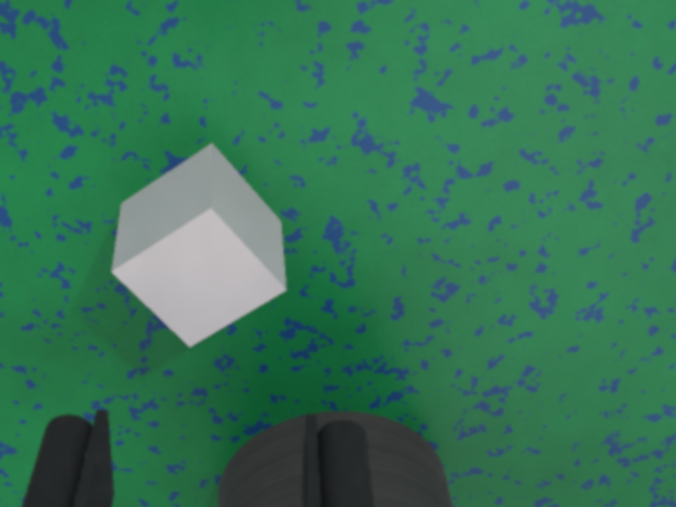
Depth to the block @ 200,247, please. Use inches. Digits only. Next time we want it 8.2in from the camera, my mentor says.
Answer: 9.2
